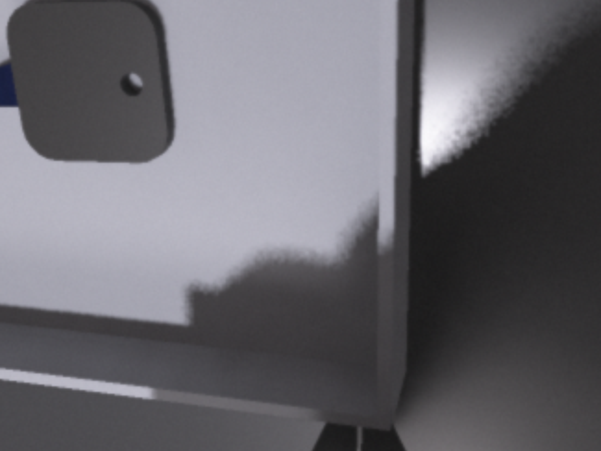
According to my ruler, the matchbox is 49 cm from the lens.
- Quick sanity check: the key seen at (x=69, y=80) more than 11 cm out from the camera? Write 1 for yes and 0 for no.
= 1
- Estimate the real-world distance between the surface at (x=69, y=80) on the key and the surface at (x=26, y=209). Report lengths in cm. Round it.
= 3
